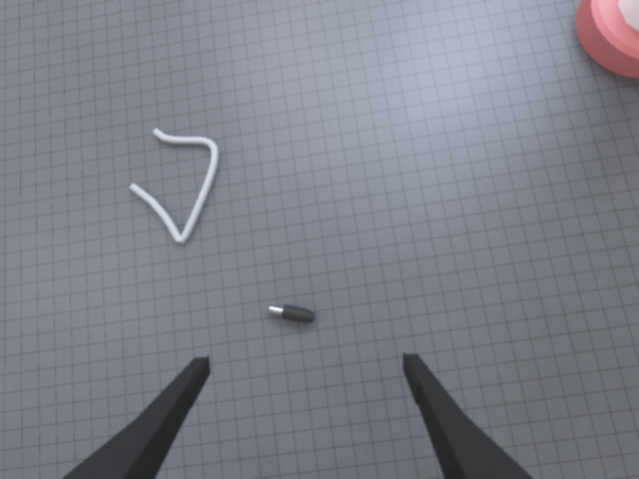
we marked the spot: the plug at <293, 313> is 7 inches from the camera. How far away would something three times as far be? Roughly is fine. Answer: Going by the figure you gave, it's 21 inches.
